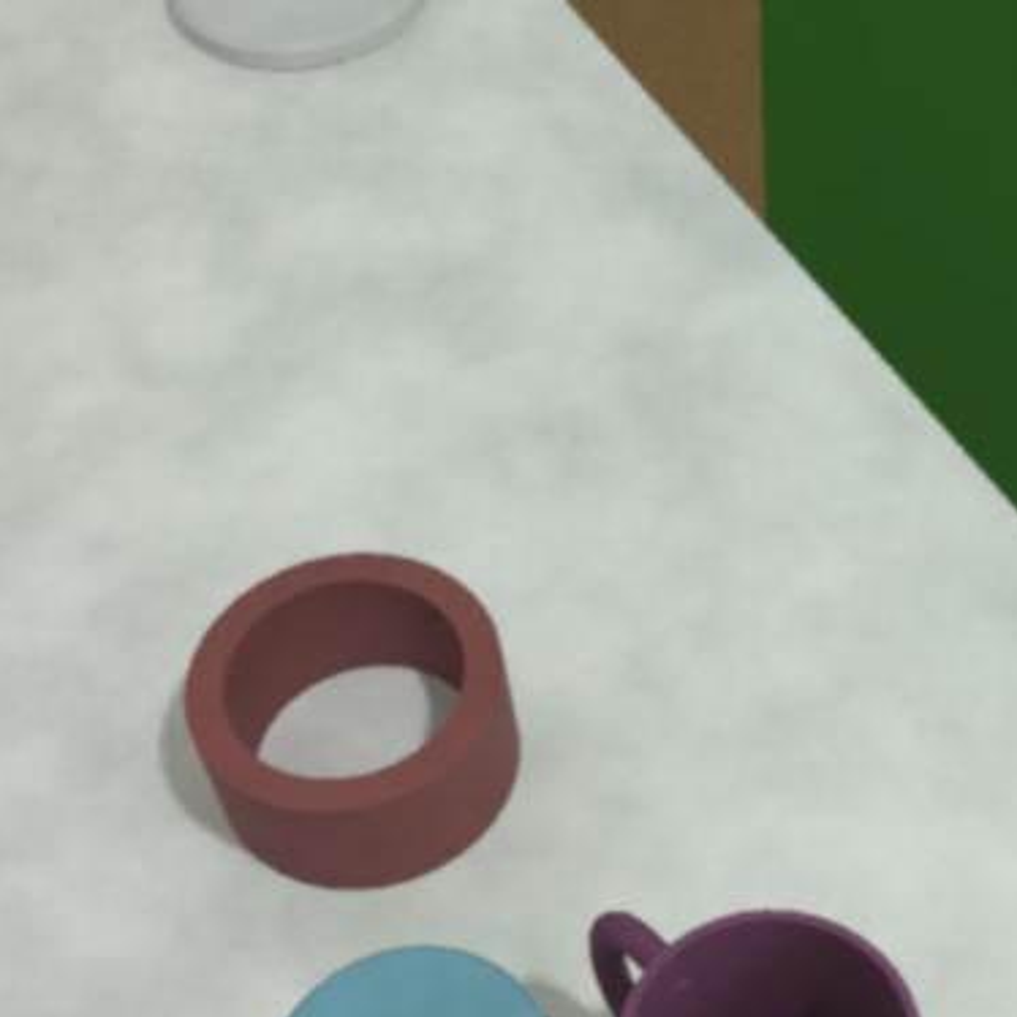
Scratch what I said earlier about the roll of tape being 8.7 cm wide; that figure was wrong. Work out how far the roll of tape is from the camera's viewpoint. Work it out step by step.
True size ≈ 9.6 cm
Edge pixels: (213, 782), (503, 658)
Apparent size = √((503 − 213)² + (782 − 658)²) = 315 px
Focal length ≈ 2030 px
Depth = focal length × true size ÷ apparent size = 2030 × 9.6 ÷ 315 = 61.9 cm
